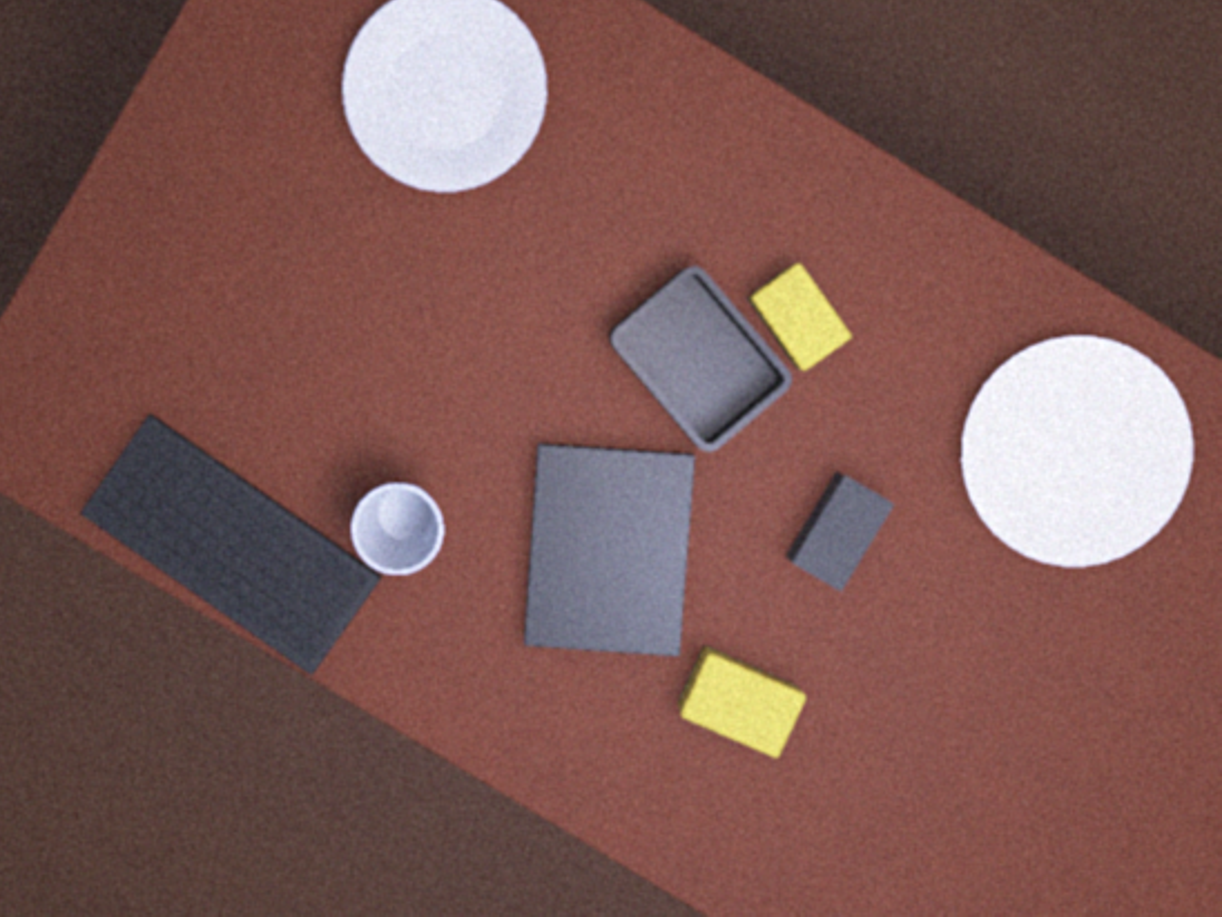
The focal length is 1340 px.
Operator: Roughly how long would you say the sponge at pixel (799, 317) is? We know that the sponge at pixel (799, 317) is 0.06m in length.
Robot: 0.06m
